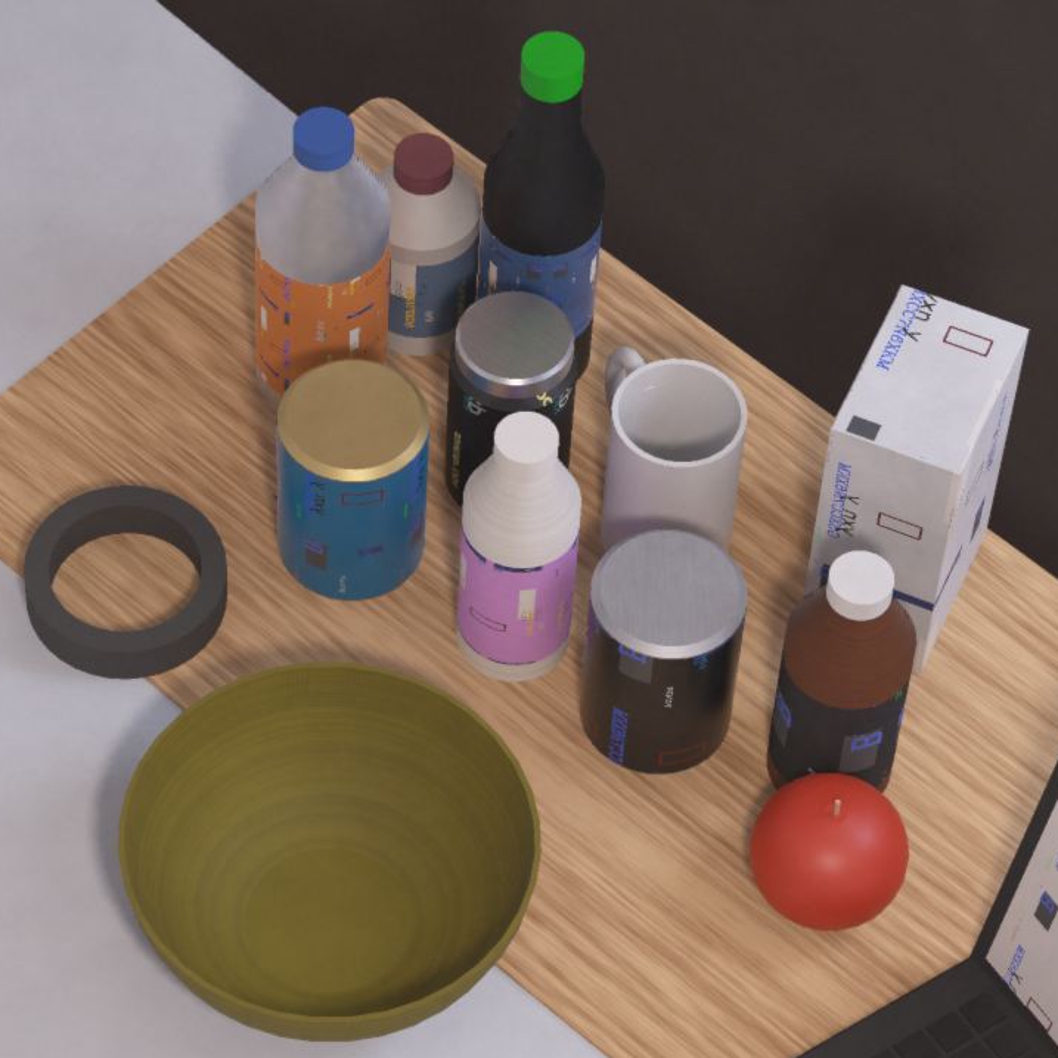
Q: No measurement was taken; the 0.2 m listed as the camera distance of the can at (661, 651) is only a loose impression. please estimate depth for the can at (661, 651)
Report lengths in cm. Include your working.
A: Physical size ≈ 7.2 cm
Edge pixels: (585, 645), (737, 659)
Apparent size = √((737 - 585)² + (659 - 645)²) = 153 px
Focal length ≈ 4650 px
Depth = focal length · physical size / apparent size = 4650 · 7.2 / 153 = 218.8 cm
